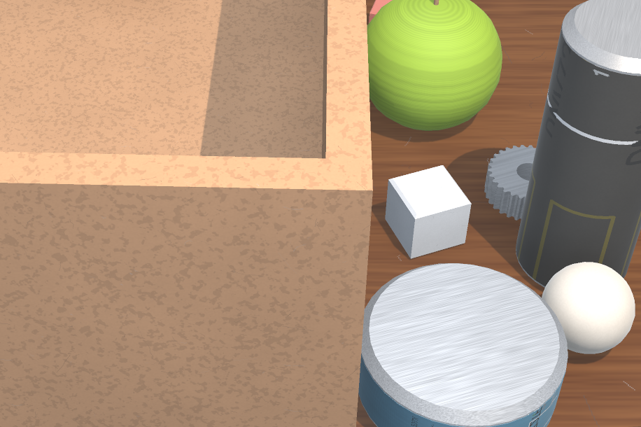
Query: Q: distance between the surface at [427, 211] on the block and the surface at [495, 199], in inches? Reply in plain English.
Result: The segment joining the surface at [427, 211] on the block and the surface at [495, 199] has a length of 2.2 inches.
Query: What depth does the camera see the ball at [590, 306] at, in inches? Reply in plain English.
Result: Along the camera's viewing axis, the ball at [590, 306] is 17.2 inches out.
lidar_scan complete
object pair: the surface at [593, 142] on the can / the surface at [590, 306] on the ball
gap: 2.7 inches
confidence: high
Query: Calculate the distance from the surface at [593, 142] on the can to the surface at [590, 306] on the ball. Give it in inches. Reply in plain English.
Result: Going straight from the surface at [593, 142] on the can to the surface at [590, 306] on the ball covers 2.7 inches.
